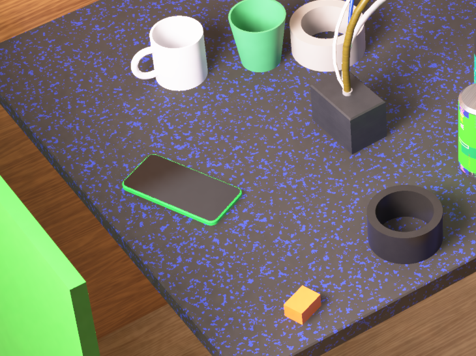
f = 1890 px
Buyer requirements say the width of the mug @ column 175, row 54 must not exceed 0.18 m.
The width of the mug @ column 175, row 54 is 0.1 m.
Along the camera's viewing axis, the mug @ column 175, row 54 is 2.68 m out.
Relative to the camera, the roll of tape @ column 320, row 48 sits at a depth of 2.71 m.
